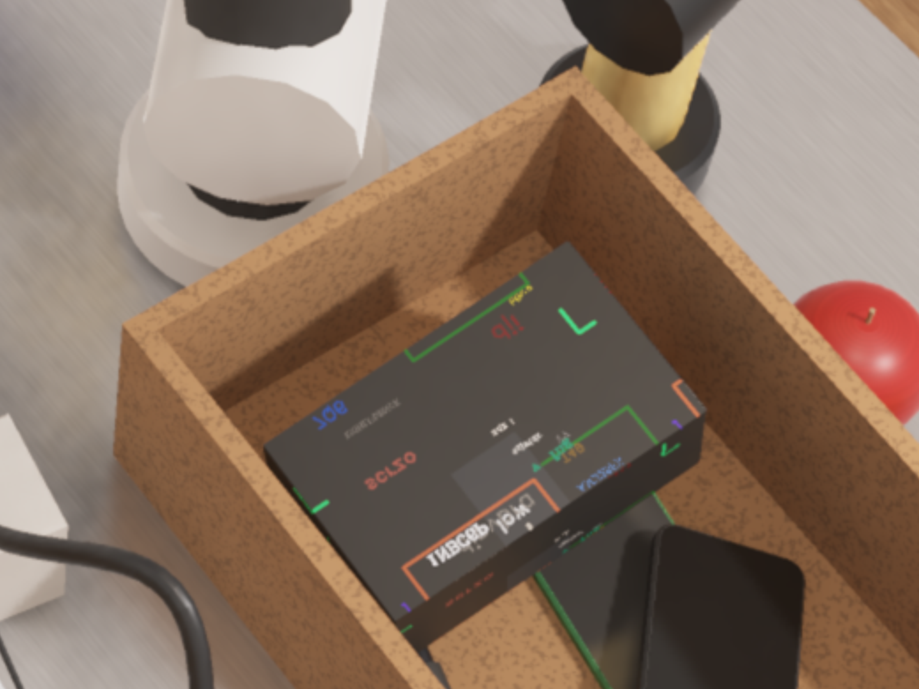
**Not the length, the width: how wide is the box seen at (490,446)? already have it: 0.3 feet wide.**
According to the information above, 0.3 feet.

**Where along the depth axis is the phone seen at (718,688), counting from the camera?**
It's 4 feet away.

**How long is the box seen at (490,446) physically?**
It's 0.4 feet long.

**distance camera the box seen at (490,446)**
Depth: 4 feet.

